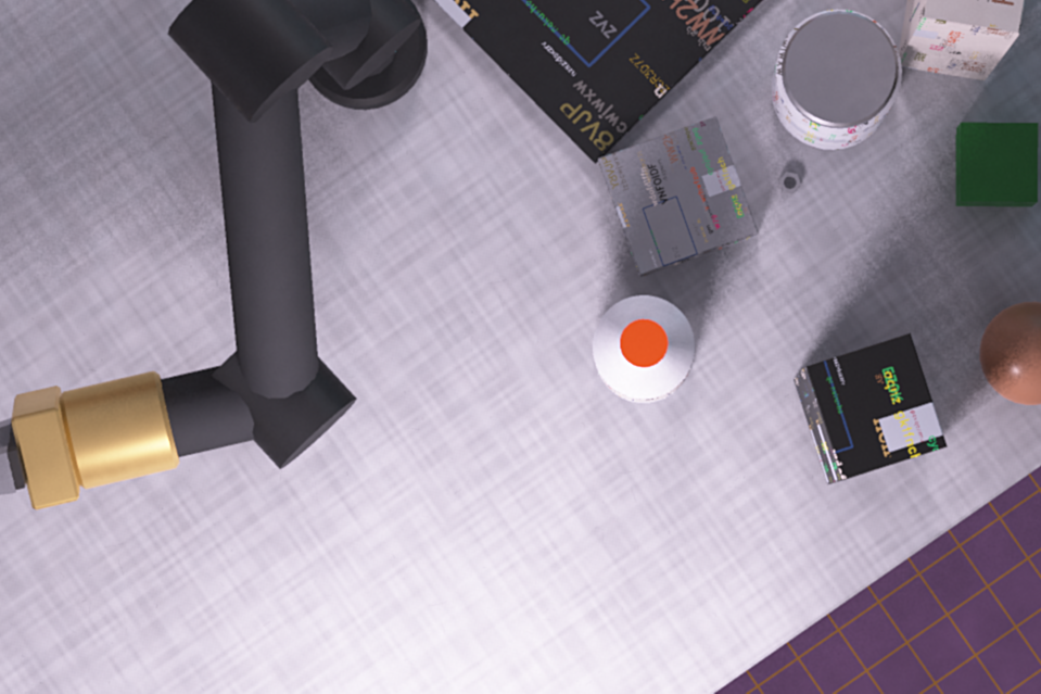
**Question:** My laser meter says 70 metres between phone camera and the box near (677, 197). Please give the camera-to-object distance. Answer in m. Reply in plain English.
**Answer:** About 2.8 metres, going by the photo. Is 70 metres a typo?

